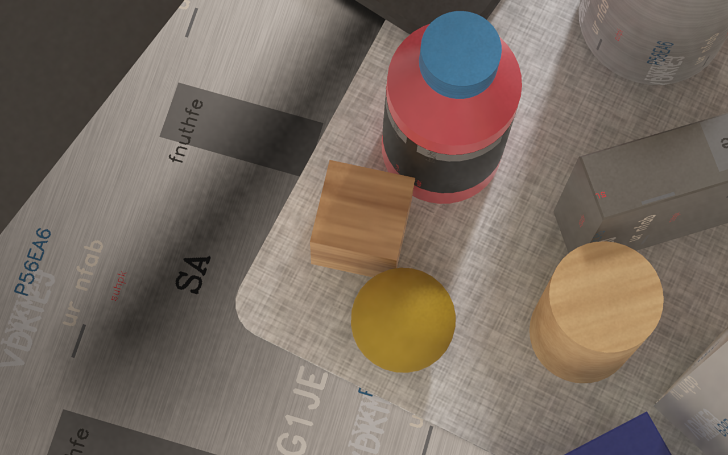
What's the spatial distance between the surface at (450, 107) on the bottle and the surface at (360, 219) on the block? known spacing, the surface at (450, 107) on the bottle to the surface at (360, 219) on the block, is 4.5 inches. It's 4.5 inches.
